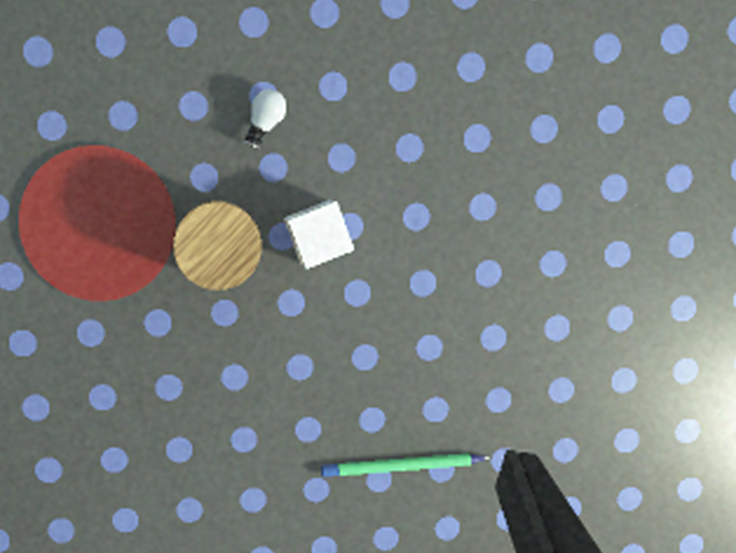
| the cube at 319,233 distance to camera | 440 mm |
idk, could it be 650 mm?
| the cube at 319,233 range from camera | 440 mm |
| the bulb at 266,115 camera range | 435 mm |
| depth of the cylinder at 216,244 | 413 mm |
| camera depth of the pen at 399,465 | 496 mm |
